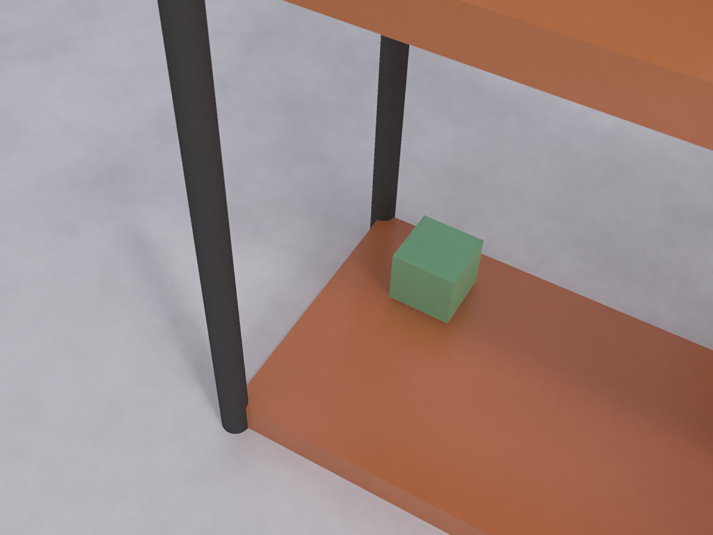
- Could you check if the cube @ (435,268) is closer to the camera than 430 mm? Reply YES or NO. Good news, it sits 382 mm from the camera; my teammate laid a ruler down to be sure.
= YES
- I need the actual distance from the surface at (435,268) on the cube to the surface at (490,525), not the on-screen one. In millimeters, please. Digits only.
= 106
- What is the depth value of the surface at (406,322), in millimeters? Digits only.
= 399
